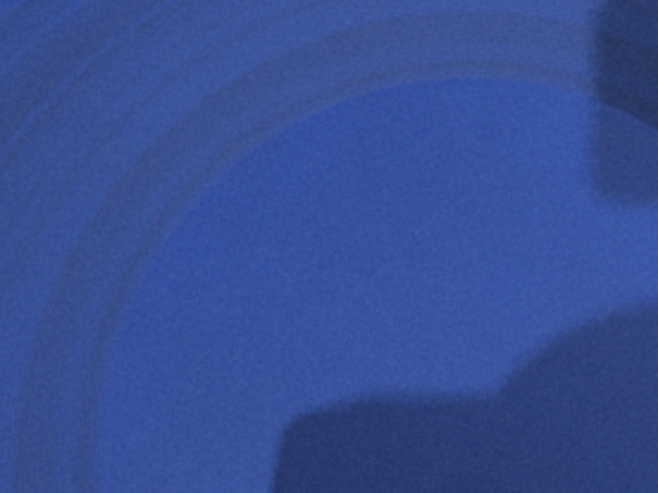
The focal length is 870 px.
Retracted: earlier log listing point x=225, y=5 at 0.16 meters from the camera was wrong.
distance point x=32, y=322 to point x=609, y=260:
0.11 meters.
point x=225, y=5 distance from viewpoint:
0.18 meters.
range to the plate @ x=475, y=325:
0.16 meters.
